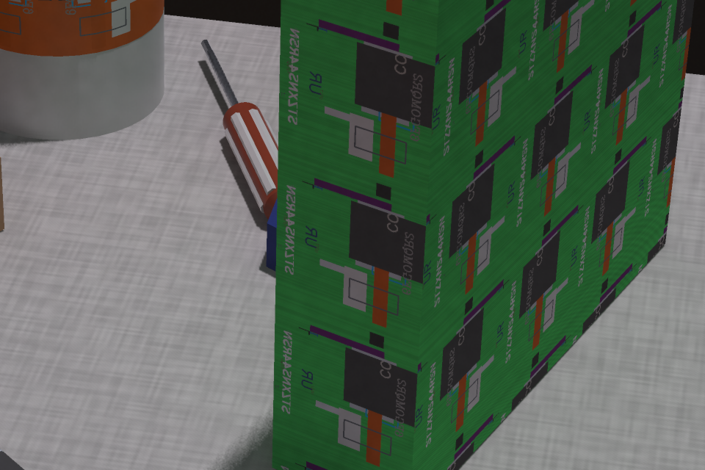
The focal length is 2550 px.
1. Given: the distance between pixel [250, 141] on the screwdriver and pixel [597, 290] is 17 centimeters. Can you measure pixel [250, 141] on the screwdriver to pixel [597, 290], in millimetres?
170 millimetres
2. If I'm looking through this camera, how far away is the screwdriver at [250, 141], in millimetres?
1062 millimetres from the camera.
